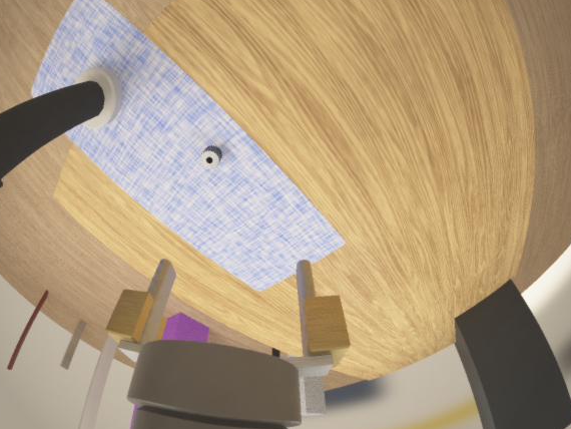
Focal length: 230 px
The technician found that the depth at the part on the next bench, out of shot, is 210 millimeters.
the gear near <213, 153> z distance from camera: 278 millimeters
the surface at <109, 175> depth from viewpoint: 301 millimeters
